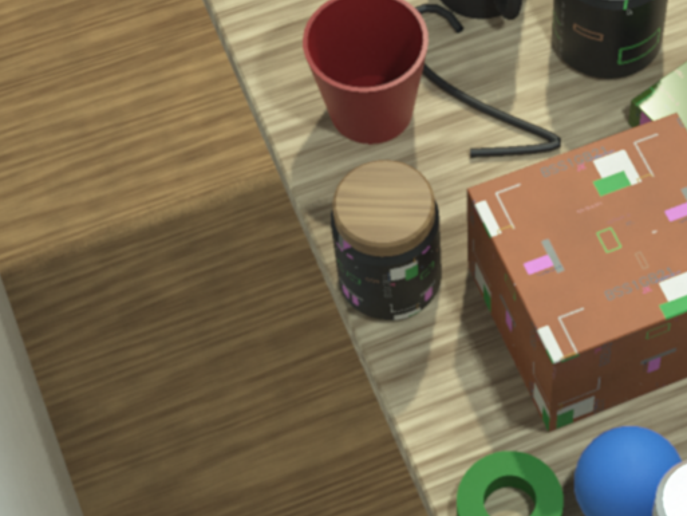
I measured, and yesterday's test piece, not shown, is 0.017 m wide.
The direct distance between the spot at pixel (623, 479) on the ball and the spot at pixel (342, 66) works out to 0.369 m.
